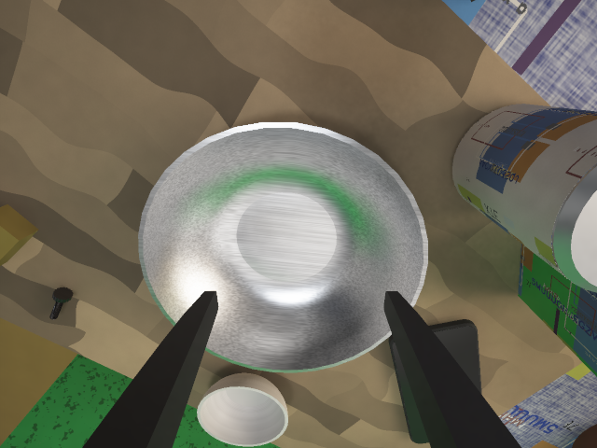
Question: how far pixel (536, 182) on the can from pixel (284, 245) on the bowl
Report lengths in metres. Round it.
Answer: About 0.17 metres.

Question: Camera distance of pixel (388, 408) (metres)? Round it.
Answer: About 0.33 metres.

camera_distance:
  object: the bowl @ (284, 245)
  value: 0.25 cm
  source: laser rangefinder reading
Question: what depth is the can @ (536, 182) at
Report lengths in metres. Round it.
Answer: About 0.14 metres.

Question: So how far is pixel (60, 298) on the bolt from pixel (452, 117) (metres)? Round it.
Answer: About 0.34 metres.

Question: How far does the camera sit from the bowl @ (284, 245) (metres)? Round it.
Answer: Roughly 0.25 metres. The 0.25 cm figure must have the wrong number or unit.

